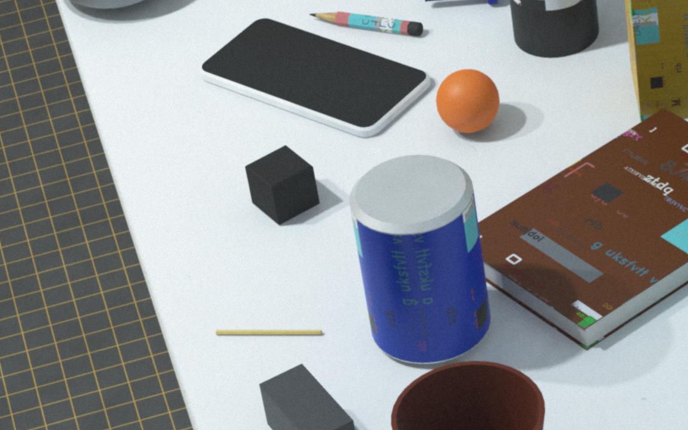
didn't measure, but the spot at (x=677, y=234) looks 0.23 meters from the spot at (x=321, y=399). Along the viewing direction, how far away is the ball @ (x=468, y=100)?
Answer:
approx. 1.75 meters
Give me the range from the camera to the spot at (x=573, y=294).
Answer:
approx. 1.61 meters
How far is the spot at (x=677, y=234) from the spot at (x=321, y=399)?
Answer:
approx. 0.26 meters
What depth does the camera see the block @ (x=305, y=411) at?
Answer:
approx. 1.54 meters
